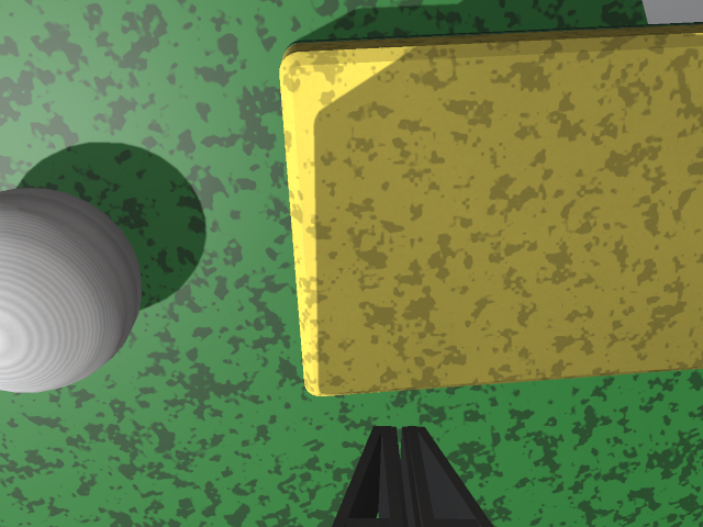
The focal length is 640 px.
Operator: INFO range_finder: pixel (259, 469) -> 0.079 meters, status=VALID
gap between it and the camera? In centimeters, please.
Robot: 7.9 centimeters
